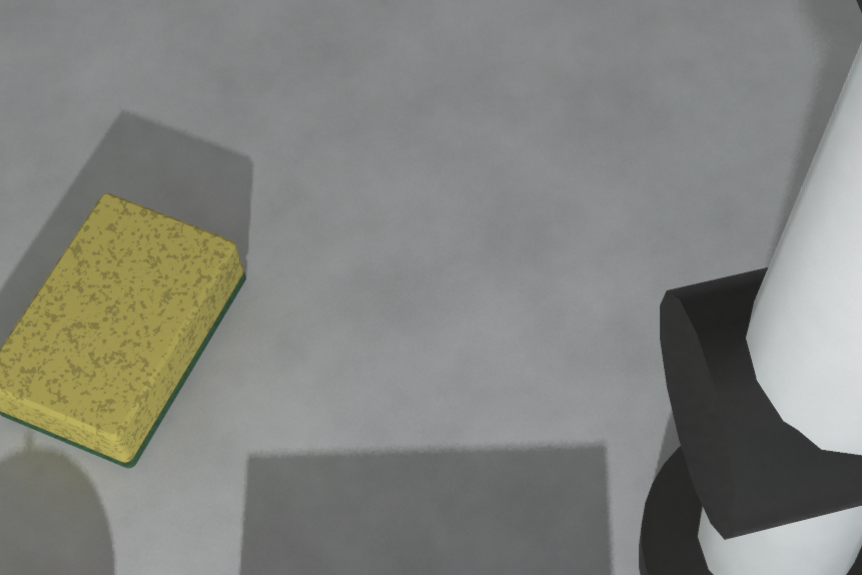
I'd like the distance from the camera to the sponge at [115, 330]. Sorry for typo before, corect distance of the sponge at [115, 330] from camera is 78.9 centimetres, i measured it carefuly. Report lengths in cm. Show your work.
Distance = 78.9 cm (from the question)
So the depth is 78.9 cm.
